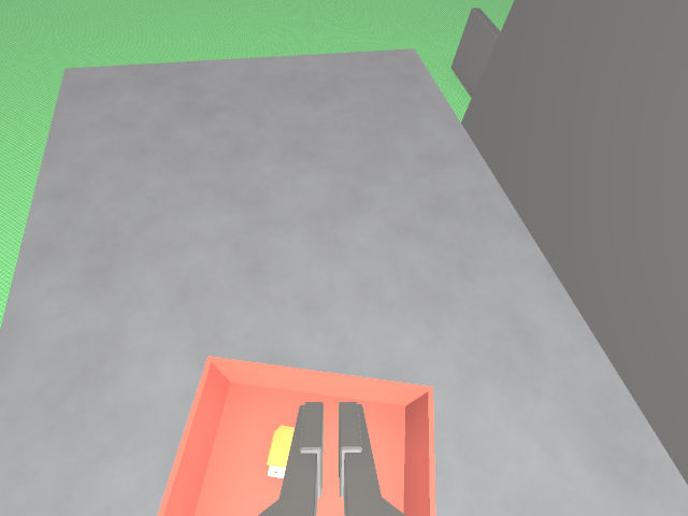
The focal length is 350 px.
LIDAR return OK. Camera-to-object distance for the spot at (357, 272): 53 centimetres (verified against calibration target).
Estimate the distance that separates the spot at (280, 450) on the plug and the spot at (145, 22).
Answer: 349 centimetres
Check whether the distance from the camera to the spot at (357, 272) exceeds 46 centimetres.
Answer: yes
